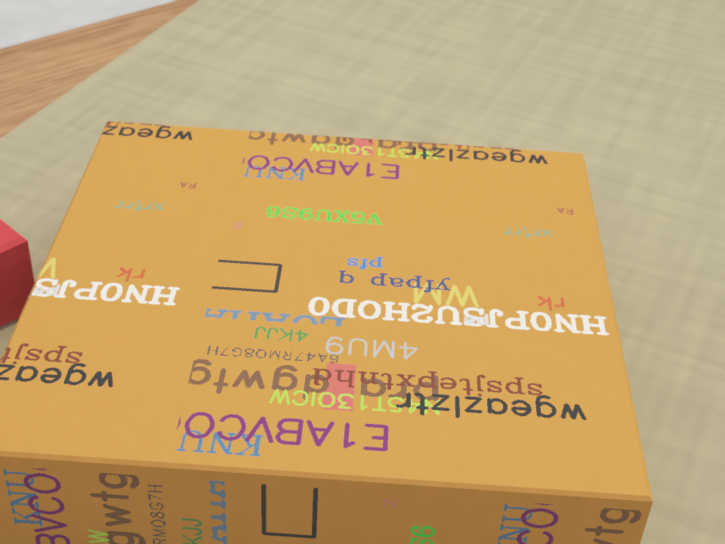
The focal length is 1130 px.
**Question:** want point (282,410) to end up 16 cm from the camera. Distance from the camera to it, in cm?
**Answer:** Point (282,410) sits about 24.9 cm away.

